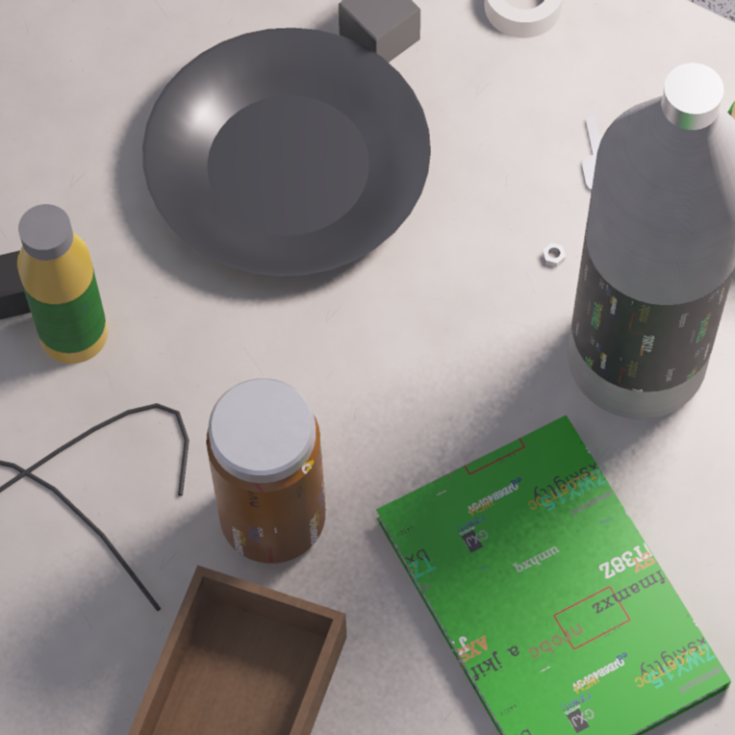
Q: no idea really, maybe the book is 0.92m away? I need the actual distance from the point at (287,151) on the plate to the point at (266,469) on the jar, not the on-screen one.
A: 0.31m.
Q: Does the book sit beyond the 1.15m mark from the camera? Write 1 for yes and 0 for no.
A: 1
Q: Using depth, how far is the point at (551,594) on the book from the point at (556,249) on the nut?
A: 0.24m.
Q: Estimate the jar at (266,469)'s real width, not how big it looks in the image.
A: 0.06m.
